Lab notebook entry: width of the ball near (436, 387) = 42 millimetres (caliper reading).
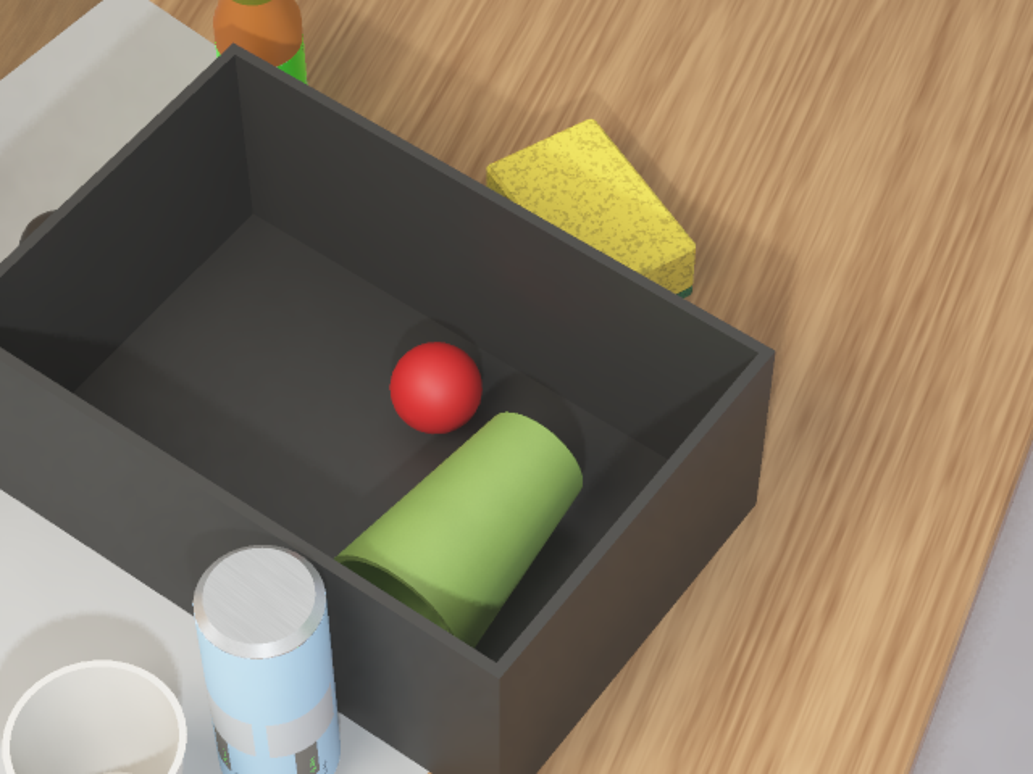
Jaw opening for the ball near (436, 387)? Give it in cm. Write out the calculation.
Real span = 4.2 cm (from the question)
Answer: 4.2 cm
